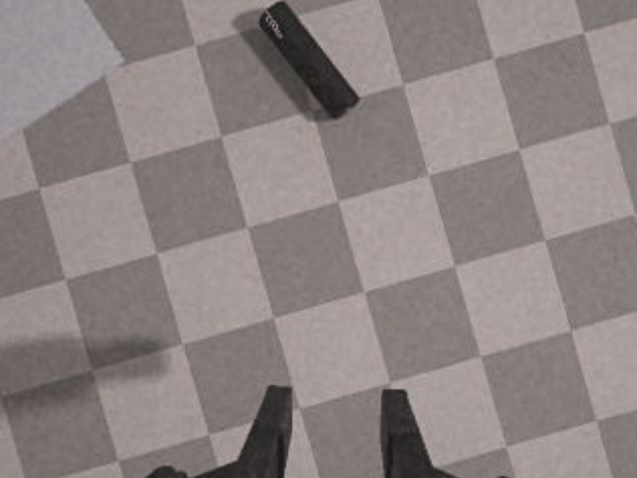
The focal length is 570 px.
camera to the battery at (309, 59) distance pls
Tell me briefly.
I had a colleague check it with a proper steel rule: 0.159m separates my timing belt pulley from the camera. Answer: It's roughly 0.229m from the lens.
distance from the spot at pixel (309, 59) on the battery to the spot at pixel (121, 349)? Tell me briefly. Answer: About 0.143m.
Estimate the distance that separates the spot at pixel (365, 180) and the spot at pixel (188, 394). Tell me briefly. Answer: Around 0.118m.
